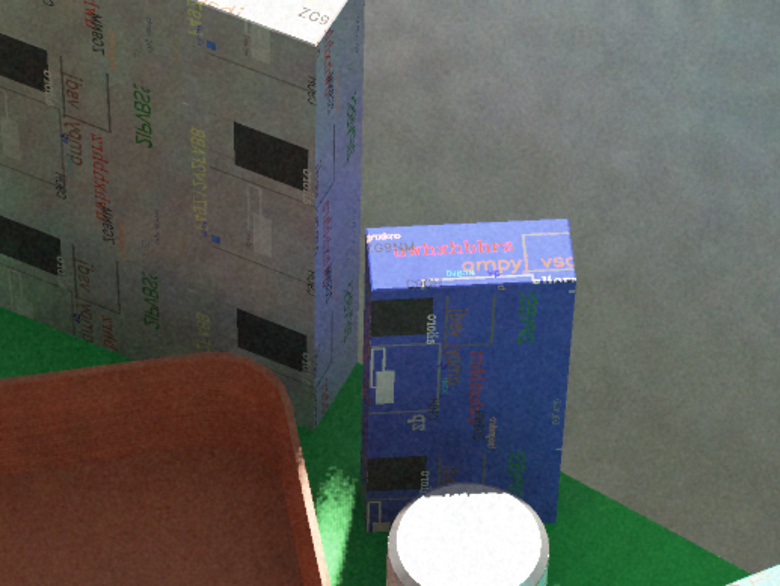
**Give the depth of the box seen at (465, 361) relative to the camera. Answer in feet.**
6.5 feet

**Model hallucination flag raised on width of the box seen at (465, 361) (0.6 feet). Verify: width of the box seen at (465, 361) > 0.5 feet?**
No

